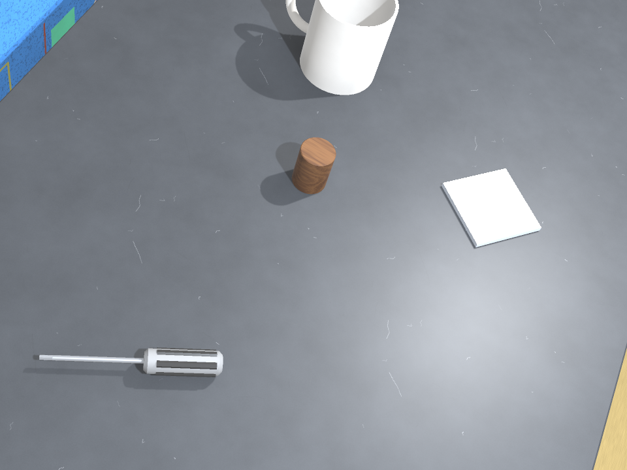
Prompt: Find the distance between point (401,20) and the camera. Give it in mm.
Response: 1031 millimeters

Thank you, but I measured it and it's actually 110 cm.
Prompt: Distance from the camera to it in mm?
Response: 1100 millimeters

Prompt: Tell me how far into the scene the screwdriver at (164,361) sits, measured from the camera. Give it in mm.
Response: 776 millimeters

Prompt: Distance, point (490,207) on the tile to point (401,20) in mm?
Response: 277 millimeters

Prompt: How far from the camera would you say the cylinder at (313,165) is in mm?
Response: 892 millimeters

